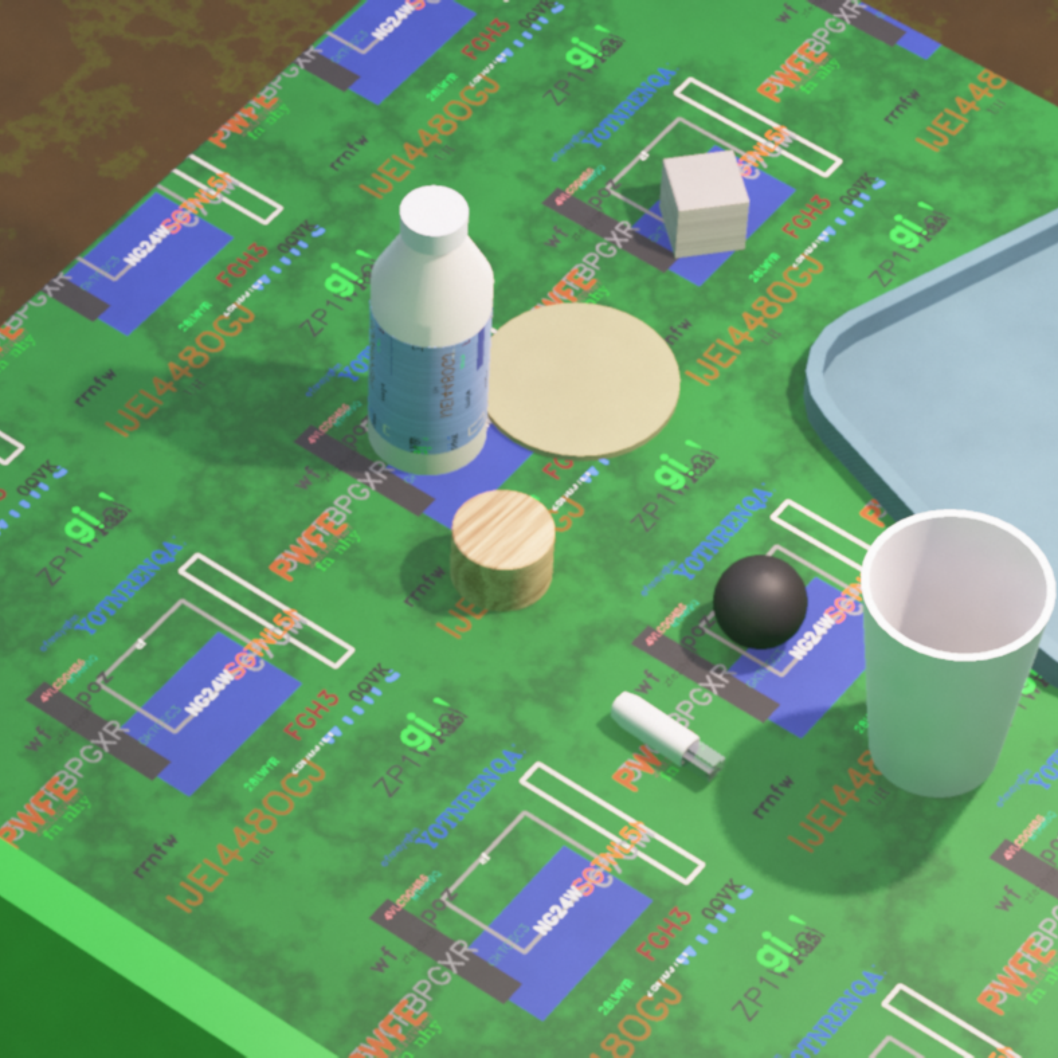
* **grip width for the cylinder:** 0.05 m.
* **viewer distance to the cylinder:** 2.46 m.
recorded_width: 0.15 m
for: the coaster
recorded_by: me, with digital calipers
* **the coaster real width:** 0.15 m.
